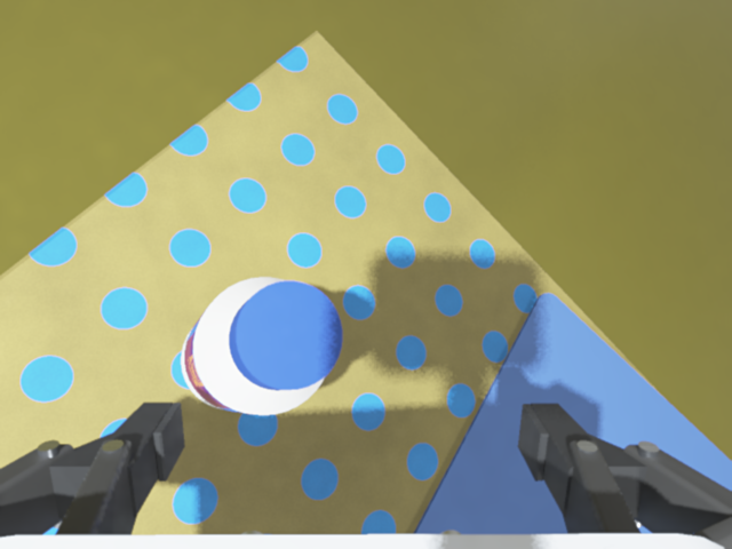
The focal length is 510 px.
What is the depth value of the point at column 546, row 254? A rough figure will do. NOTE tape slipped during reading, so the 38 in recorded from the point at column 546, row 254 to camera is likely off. About 54 in.
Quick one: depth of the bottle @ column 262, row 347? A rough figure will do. About 5 in.
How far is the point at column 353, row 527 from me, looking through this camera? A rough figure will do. About 9 in.
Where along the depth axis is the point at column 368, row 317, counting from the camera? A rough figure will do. About 10 in.
